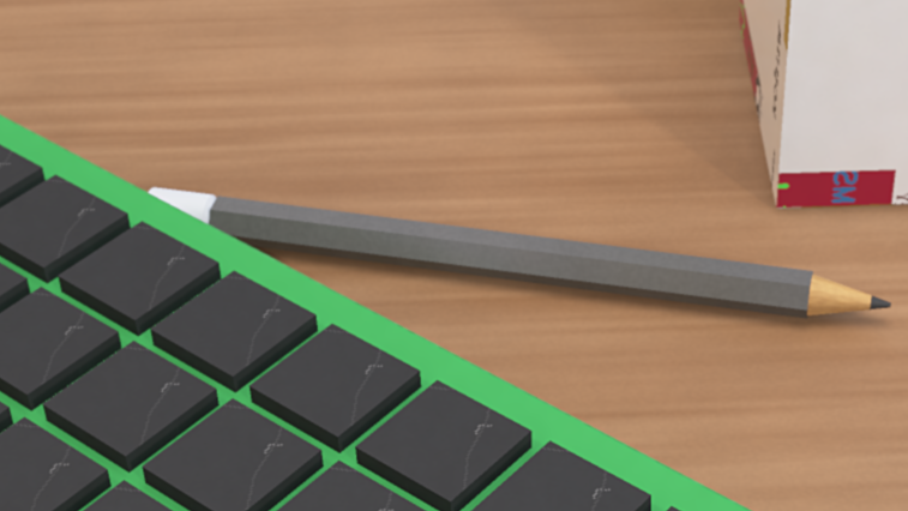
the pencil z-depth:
0.298 m
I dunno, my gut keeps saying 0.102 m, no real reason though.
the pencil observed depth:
0.298 m
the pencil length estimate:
0.109 m
